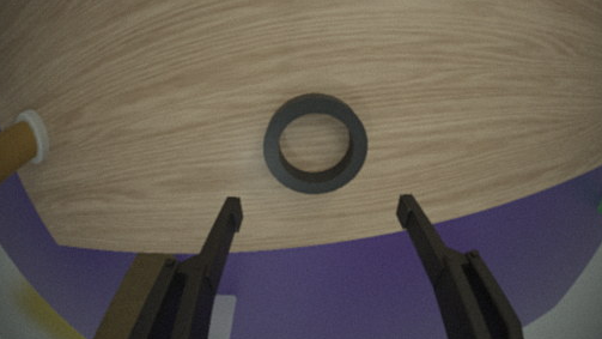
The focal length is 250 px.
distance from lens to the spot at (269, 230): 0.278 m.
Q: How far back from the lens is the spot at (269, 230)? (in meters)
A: 0.278 m
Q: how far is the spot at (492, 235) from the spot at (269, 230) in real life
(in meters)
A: About 1.379 m
